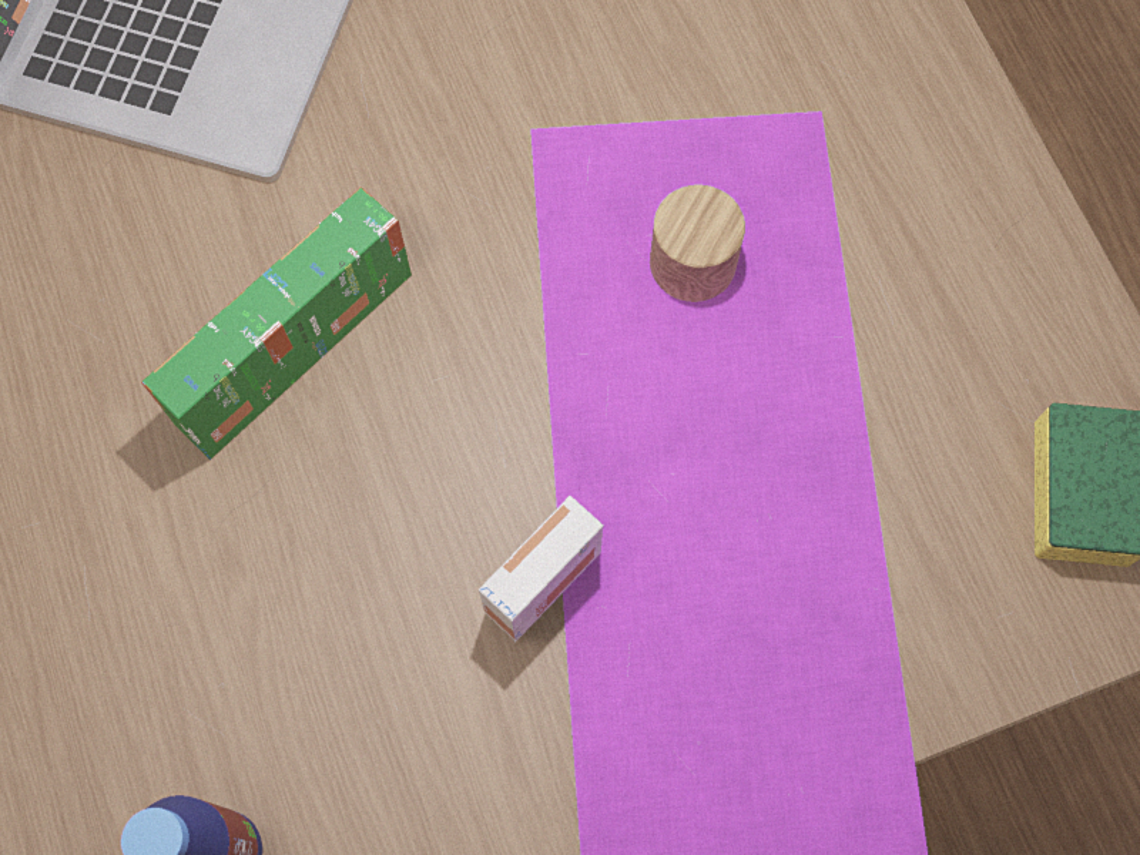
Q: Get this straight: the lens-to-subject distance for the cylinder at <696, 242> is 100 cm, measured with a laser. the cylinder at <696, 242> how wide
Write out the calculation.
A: Depth ~ 100.0 cm, as given
Edge pixels: (653, 232), (738, 253)
Apparent size = sqrt((738 - 653)**2 + (253 - 232)**2) = 88 px
Focal length ~ 1450 px
Real size = depth * apparent size / focal length = 100.0 * 88 / 1450 = 6.1 cm
